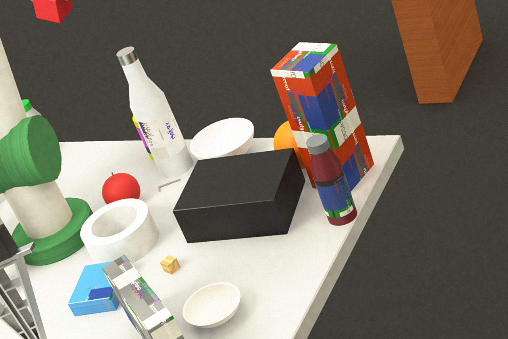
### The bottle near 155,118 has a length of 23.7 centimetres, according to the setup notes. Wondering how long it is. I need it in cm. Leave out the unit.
23.7

